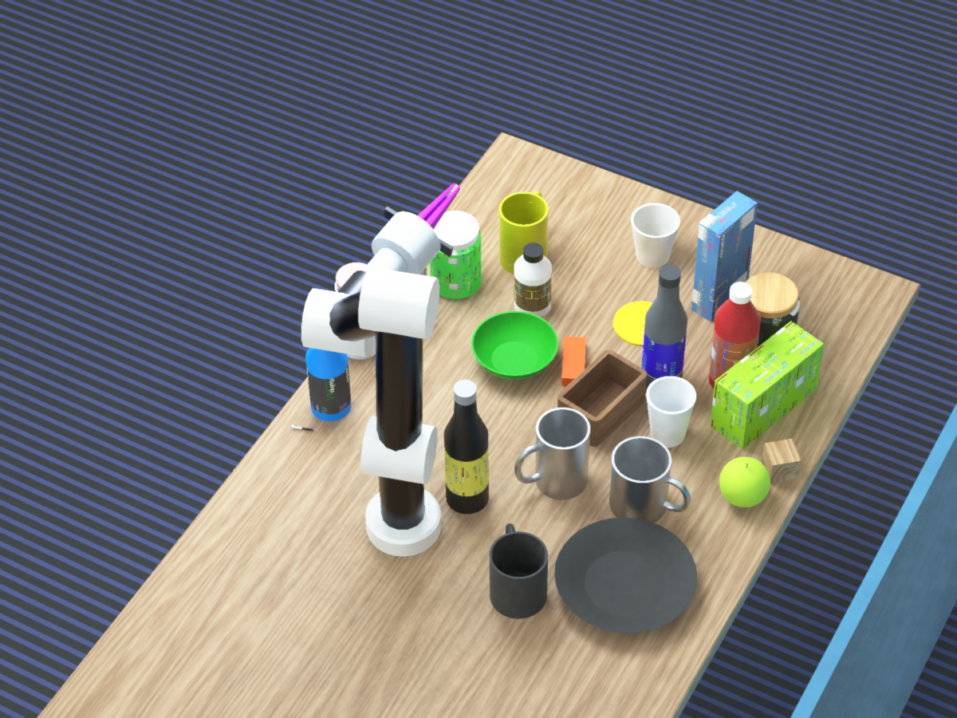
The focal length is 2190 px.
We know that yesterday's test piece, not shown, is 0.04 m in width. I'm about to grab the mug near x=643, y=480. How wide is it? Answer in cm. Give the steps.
Depth ≈ 296.3 cm
Edges: (611, 477), (679, 481)
Size in the image = sqrt((679 - 611)^2 + (481 - 477)^2) = 68 px
Actual size = depth * size in the image / focal length = 296.3 * 68 / 2190 = 9.2 cm
